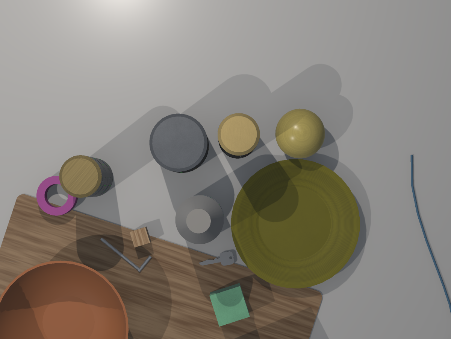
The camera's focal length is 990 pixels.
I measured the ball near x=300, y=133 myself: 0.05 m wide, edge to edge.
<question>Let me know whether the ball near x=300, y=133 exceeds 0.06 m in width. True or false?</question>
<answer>False</answer>
